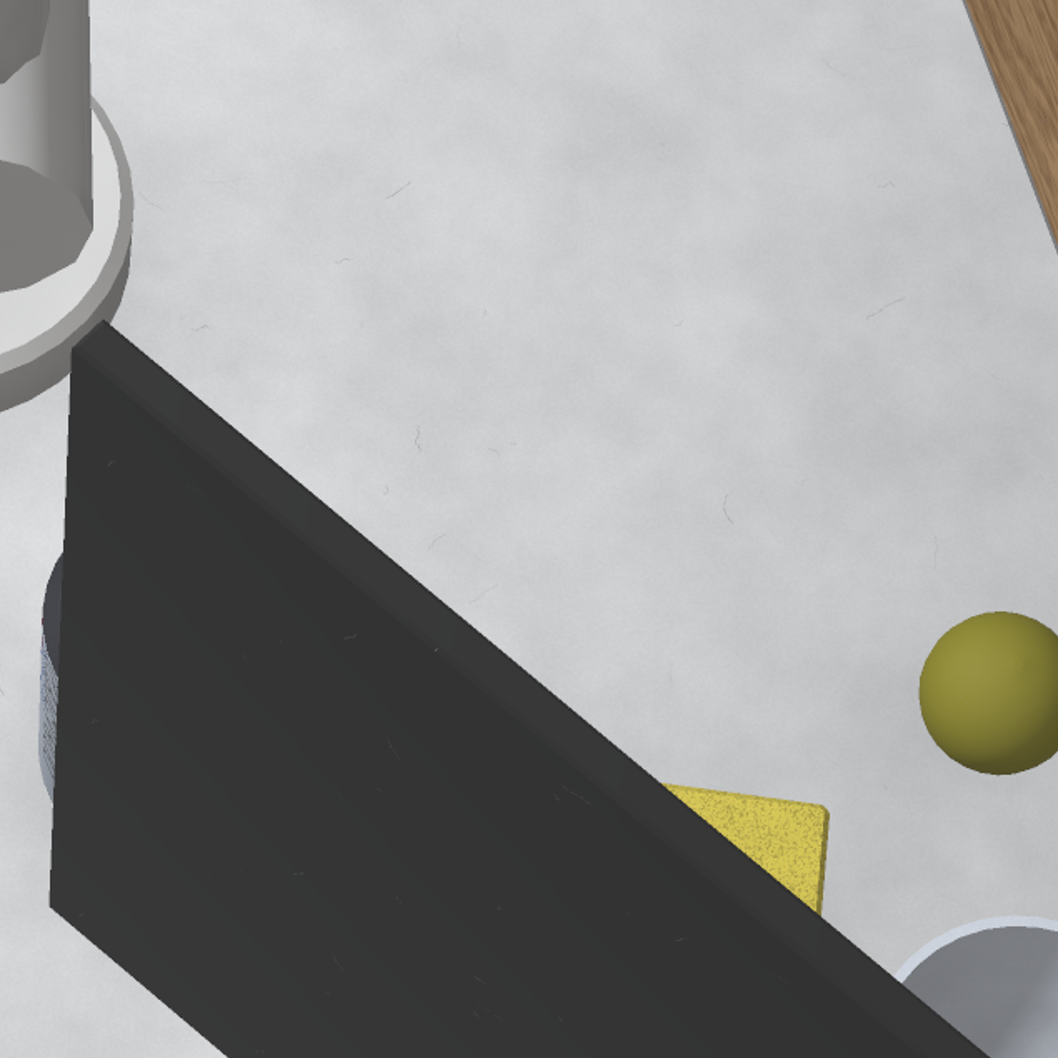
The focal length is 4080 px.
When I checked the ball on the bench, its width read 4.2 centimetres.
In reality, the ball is 4.2 centimetres wide.
